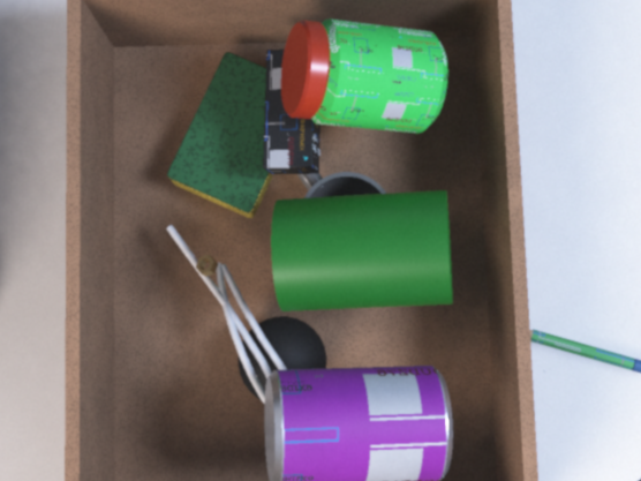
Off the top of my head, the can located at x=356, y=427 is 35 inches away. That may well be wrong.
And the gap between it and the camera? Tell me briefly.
It's 26 inches away.
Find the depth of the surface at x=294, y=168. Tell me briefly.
Around 30 inches.
